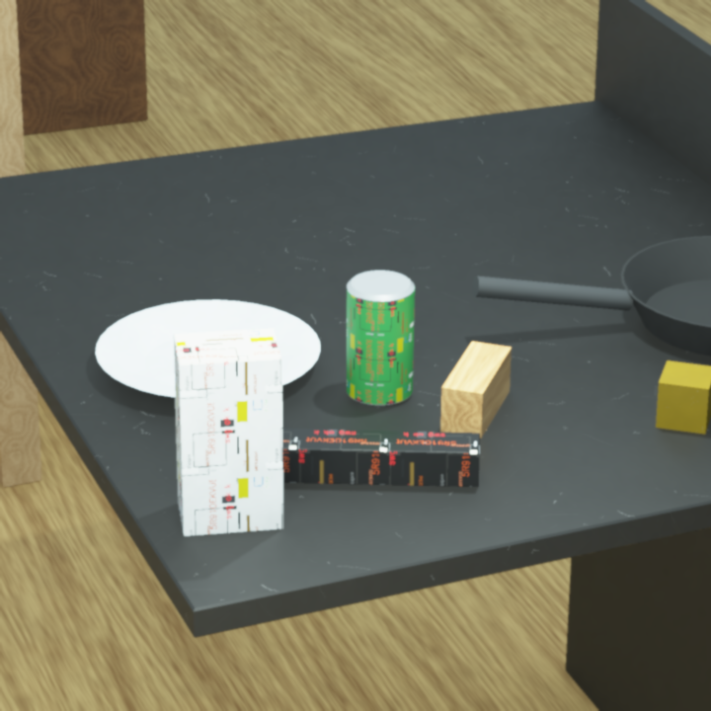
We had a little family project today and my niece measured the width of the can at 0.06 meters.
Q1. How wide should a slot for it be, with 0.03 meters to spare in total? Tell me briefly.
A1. That would be 0.09 meters.

